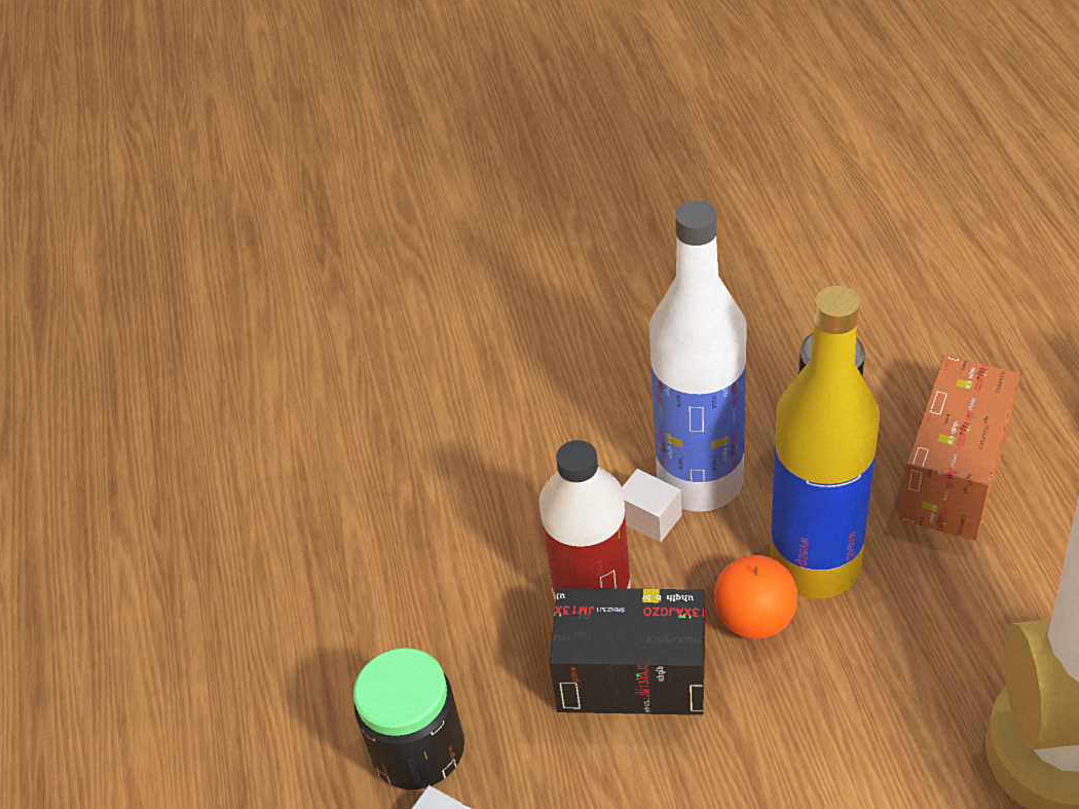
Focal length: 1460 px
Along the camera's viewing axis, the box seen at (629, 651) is 1.07 m out.
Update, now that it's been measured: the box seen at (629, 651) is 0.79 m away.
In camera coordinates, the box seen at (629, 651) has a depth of 0.79 m.
